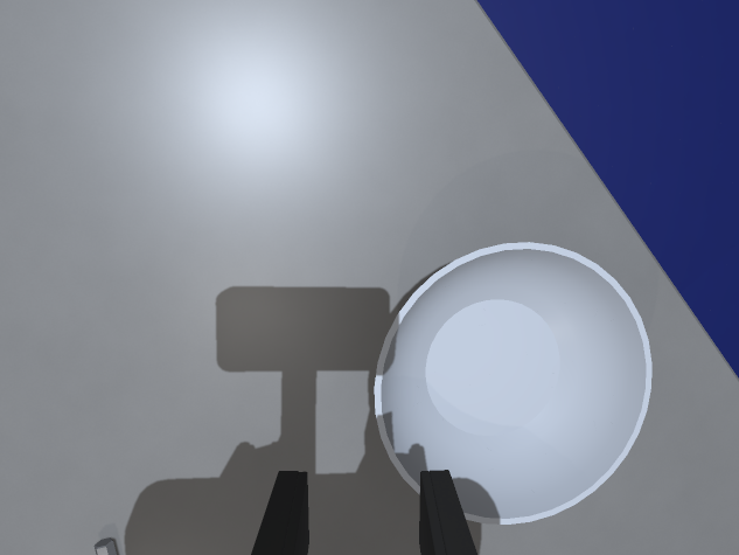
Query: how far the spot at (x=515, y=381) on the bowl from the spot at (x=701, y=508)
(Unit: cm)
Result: Roughly 14 centimetres.
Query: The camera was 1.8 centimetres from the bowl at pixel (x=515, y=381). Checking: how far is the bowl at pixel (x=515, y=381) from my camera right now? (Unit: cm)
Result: That 1.8 centimetres doesn't fit this picture. I'd estimate 30.8 centimetres.
